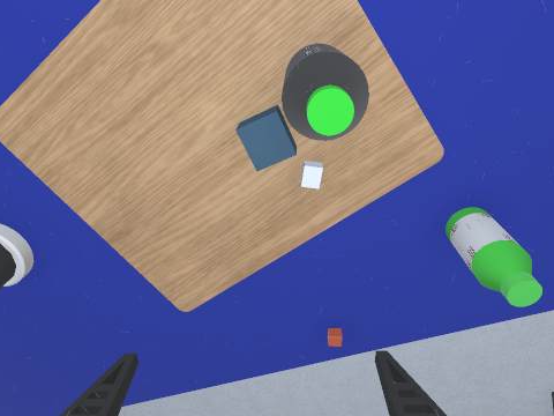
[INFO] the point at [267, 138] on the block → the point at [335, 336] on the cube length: 297 mm
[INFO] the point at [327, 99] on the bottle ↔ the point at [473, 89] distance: 230 mm
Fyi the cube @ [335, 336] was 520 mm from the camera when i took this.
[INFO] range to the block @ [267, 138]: 384 mm
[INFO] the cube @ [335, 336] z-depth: 520 mm
